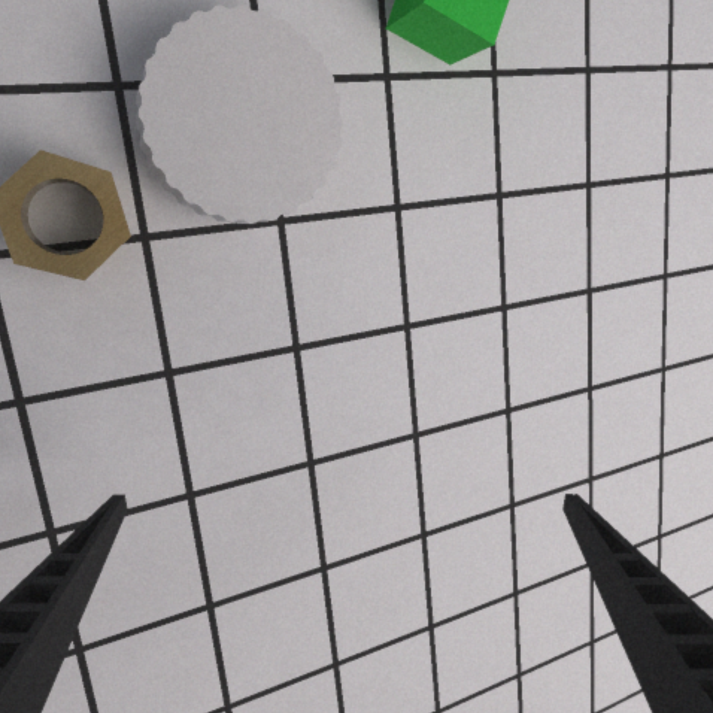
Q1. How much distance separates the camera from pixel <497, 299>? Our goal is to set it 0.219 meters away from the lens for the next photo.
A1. 0.197 meters.

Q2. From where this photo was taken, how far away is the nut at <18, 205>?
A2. 0.125 meters.

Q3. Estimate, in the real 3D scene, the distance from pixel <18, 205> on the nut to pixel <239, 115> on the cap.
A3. 0.054 meters.

